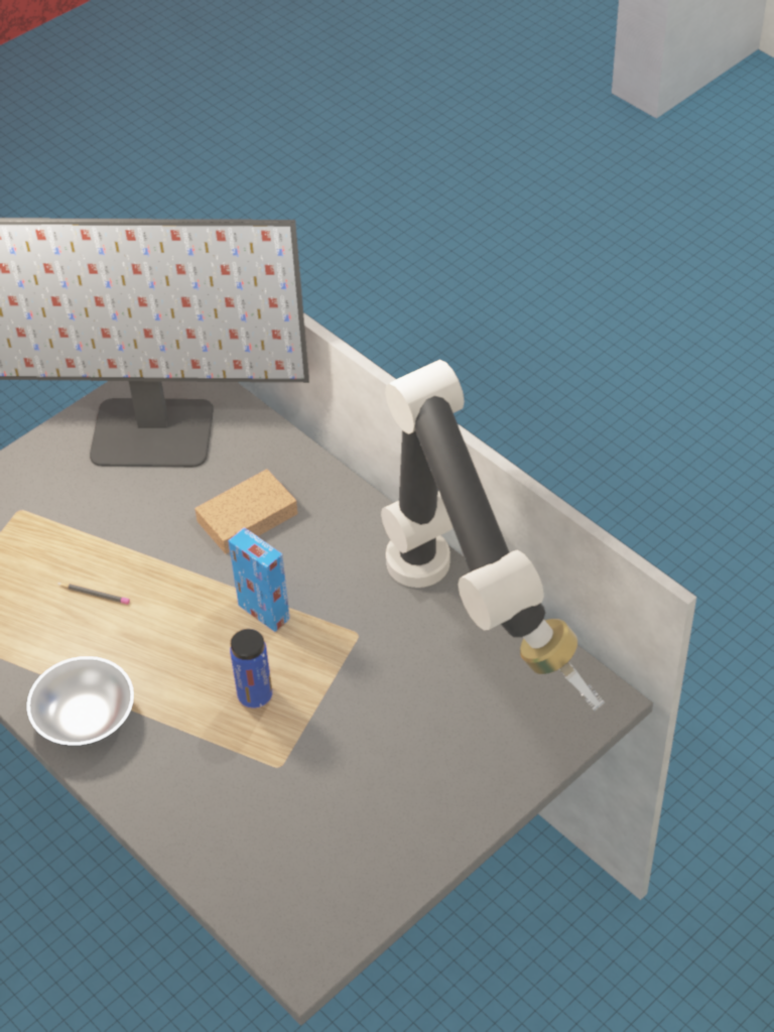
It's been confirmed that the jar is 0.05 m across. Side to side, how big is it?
0.05 m

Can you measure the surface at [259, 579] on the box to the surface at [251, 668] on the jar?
0.15 m

